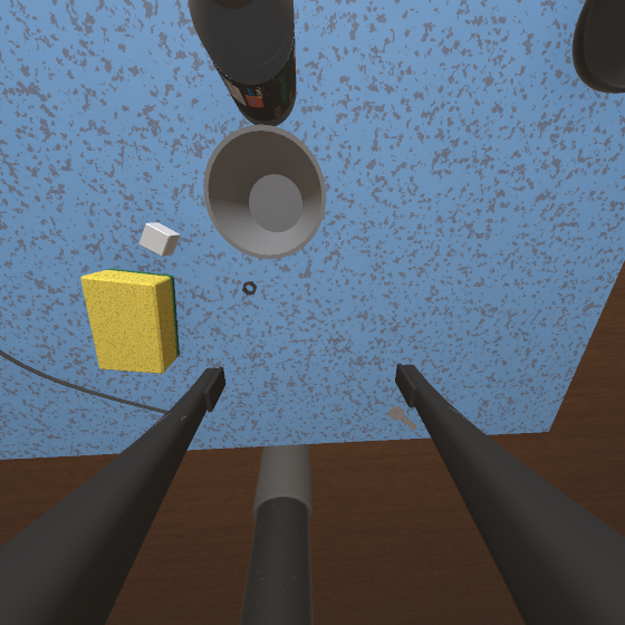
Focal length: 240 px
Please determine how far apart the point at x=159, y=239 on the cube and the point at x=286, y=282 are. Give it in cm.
12.1 centimetres.
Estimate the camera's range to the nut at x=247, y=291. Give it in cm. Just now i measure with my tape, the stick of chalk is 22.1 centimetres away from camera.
25.3 centimetres.
